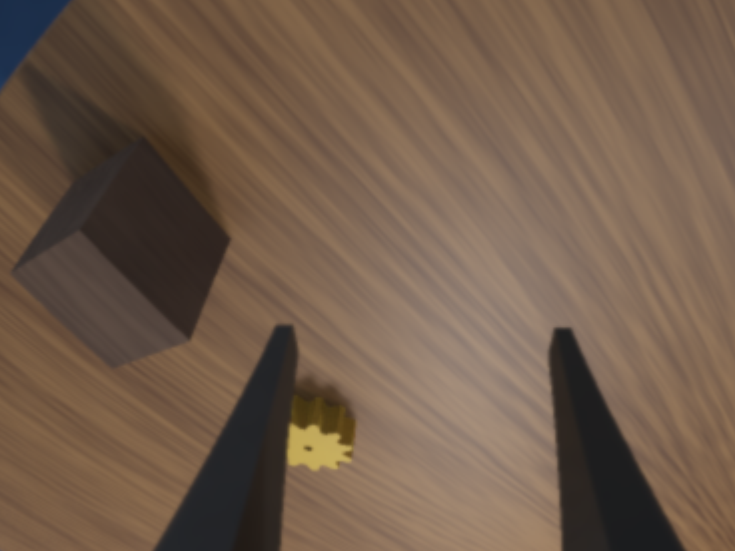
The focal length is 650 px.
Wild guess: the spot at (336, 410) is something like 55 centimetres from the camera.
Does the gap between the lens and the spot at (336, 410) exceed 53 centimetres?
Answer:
No
